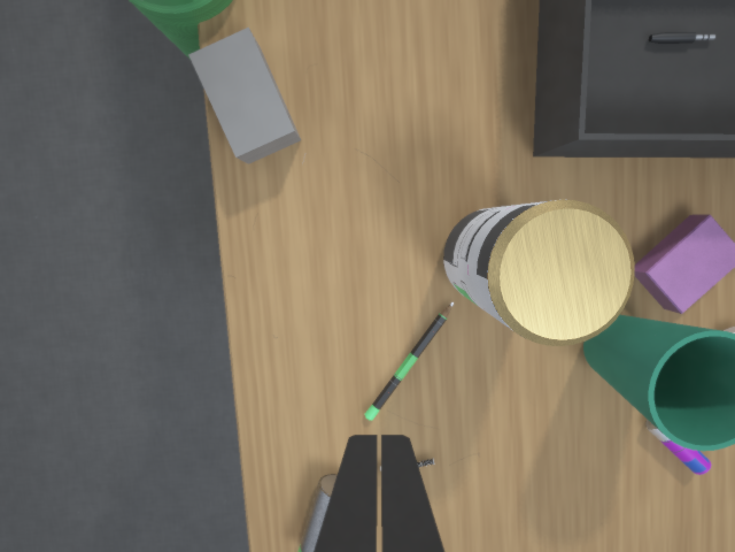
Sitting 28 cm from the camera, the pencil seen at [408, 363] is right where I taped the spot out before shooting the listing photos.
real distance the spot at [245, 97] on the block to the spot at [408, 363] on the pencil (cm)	17.4
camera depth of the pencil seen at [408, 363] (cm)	28
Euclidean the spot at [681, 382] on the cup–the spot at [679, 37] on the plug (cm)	19
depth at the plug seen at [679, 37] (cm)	25.9
